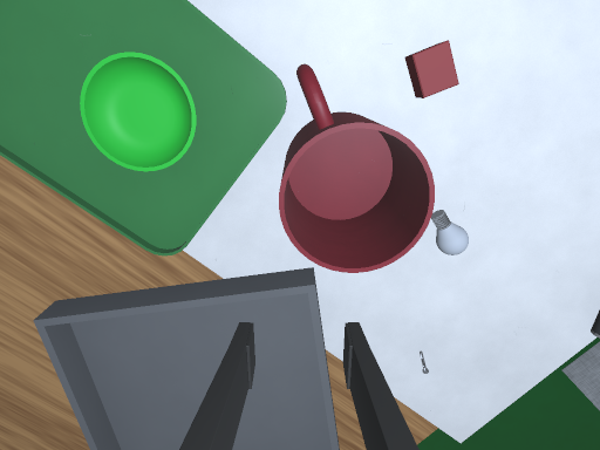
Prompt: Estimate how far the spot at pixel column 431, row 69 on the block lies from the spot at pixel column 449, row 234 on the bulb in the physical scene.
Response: about 12.5 centimeters

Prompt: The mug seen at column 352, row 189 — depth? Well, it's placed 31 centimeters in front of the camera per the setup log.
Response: 31 centimeters

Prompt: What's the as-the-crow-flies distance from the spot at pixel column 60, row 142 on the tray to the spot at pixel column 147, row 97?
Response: about 8.1 centimeters

